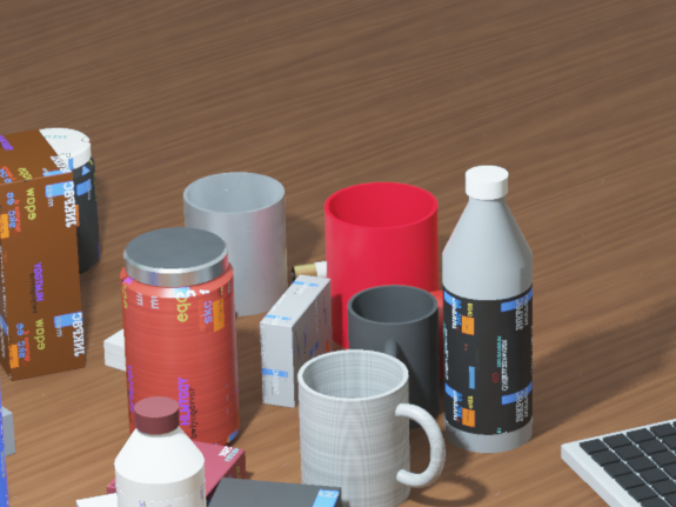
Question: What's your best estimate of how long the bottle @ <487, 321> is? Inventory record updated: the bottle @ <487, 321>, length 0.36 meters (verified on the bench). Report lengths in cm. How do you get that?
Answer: True span ~ 36.0 cm (as stated)
No estimate is needed, so the answer is 36.0 cm.
